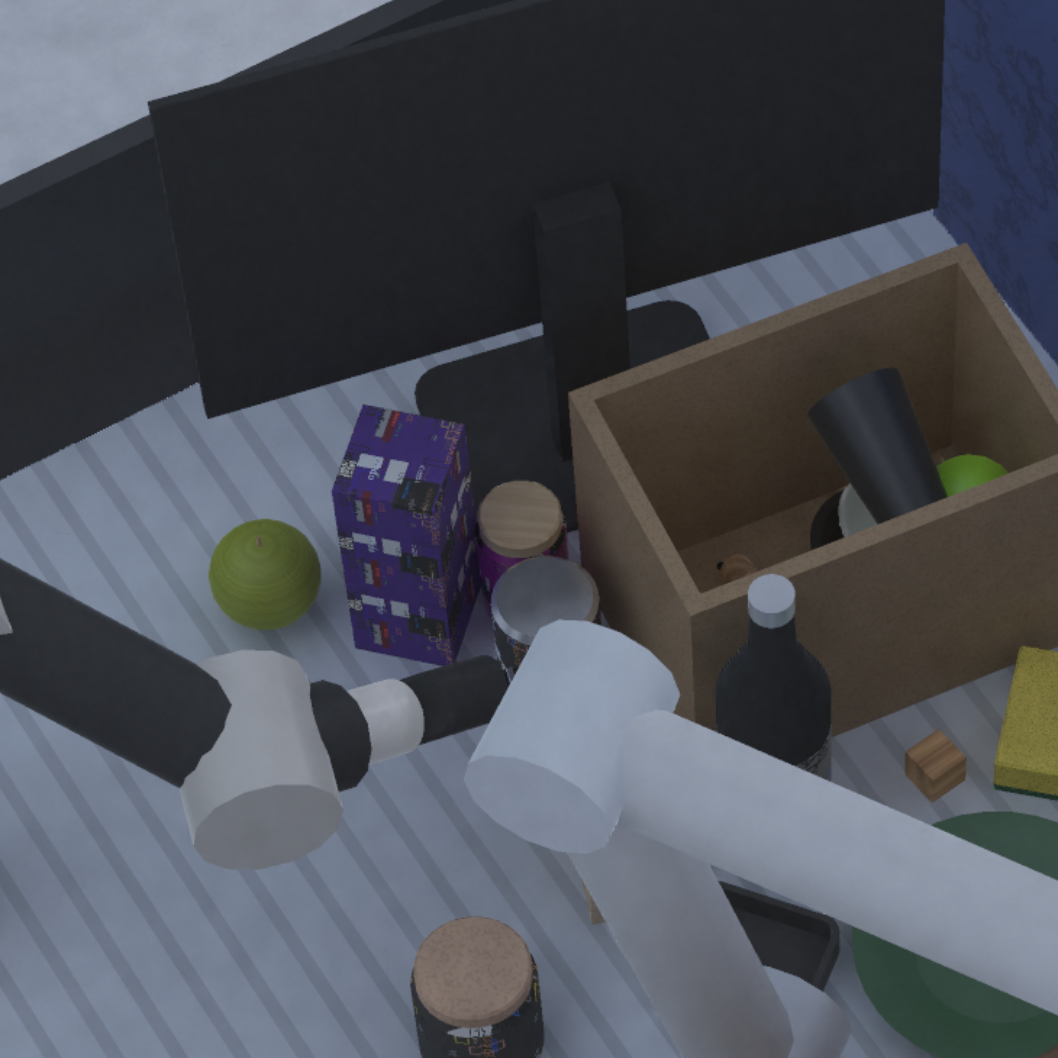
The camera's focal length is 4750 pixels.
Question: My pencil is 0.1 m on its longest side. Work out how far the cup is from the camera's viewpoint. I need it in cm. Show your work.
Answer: True size ≈ 9.6 cm
Opposite edges: (849, 383), (900, 514)
Size in pixels = √((900 - 849)² + (514 - 383)²) = 141 px
Depth = focal length × true size / size in pixels = 4750 × 9.6 / 141 = 323.4 cm
